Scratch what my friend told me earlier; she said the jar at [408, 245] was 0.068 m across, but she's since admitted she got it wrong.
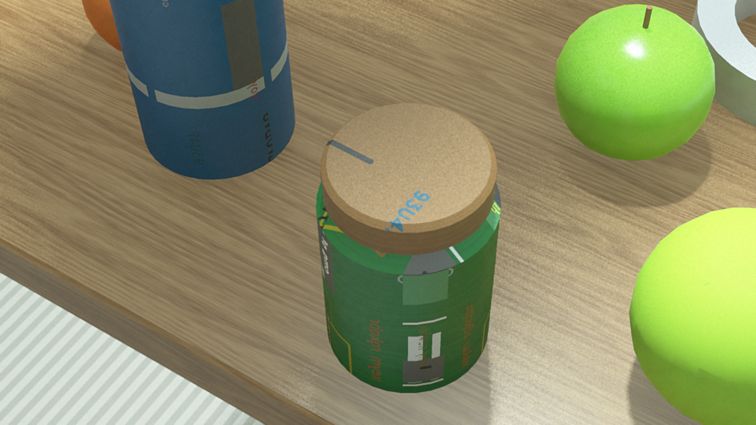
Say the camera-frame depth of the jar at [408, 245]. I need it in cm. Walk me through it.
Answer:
Physical span ≈ 6.0 cm
Edge pixels: (319, 239), (495, 257)
Span in the image = √((495 - 319)² + (257 - 239)²) = 177 px
Focal length ≈ 1110 px
Depth = focal length × physical span / span in the image = 1110 × 6.0 / 177 = 37.6 cm
